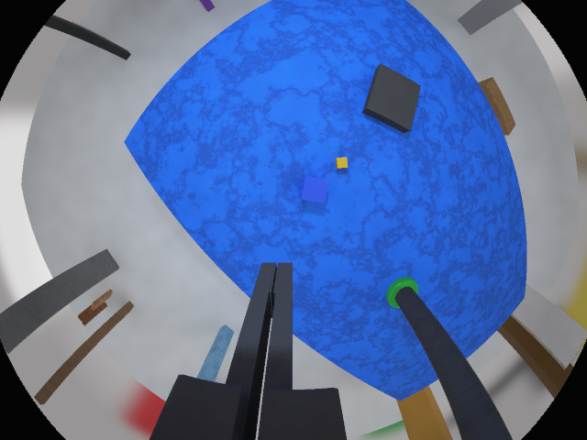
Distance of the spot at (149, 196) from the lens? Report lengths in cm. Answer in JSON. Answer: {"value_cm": 106.7}
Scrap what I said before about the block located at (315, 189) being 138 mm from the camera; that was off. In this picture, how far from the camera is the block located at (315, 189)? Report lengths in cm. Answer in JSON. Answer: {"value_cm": 35.2}
